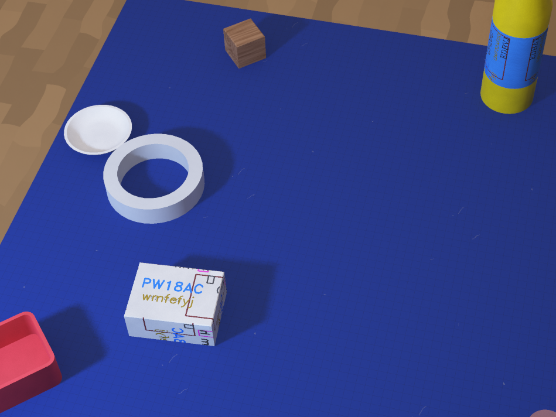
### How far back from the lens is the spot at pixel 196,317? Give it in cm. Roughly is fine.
103 centimeters

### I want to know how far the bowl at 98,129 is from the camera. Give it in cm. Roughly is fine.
123 centimeters

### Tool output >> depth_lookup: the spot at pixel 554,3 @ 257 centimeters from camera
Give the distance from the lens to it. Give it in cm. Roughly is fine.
257 centimeters

